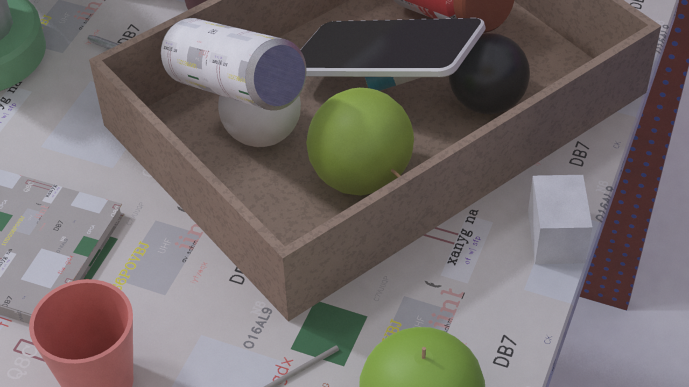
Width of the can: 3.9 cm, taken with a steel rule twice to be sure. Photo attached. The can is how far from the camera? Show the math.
Physical span: about 3.9 cm (as stated)
Edge pixels: (225, 96), (241, 29)
Apparent span = sqrt((241 - 225)^2 + (96 - 29)^2) = 69 px
Focal length: about 1280 px
Depth = focal length * physical span / apparent span = 1280 * 3.9 / 69 = 72.3 cm
